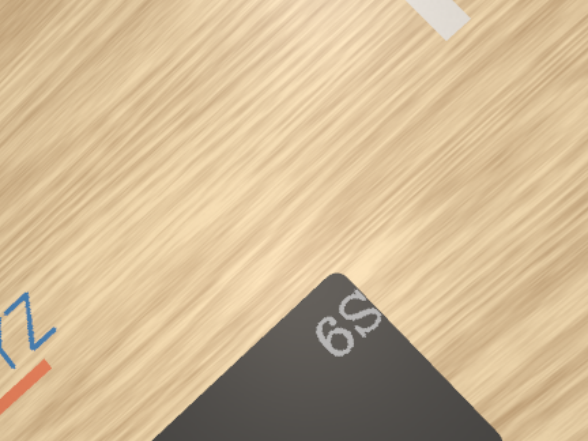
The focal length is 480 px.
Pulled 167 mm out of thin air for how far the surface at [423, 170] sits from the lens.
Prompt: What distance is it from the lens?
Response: Around 115 mm

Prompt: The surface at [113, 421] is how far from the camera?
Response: Around 111 mm

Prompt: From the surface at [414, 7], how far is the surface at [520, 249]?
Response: Around 61 mm

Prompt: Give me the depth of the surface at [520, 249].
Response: Around 113 mm

